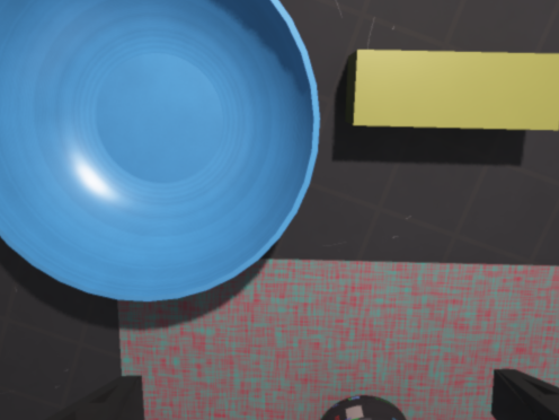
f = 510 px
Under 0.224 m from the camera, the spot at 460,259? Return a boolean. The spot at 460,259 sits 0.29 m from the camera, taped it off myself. False
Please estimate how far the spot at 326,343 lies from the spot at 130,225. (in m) I get 0.131 m.
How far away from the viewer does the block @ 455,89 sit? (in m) 0.233 m.
